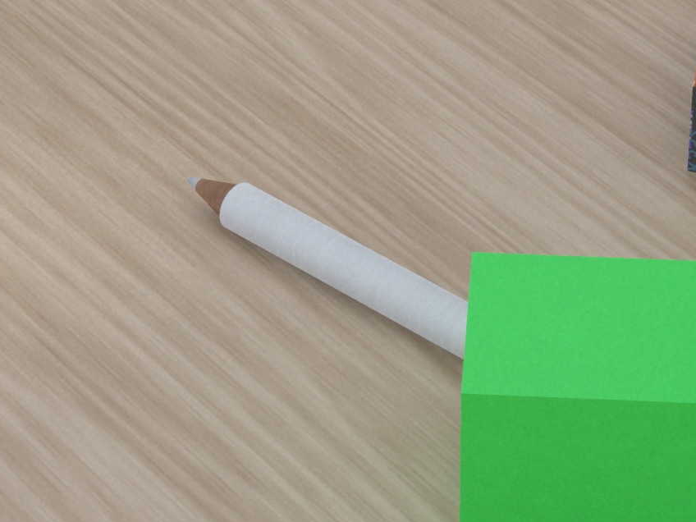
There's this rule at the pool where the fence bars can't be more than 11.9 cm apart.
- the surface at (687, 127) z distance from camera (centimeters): 88.3
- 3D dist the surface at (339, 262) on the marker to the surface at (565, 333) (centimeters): 10.3
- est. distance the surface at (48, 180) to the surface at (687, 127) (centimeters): 17.7
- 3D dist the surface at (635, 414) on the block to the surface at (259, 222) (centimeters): 15.4
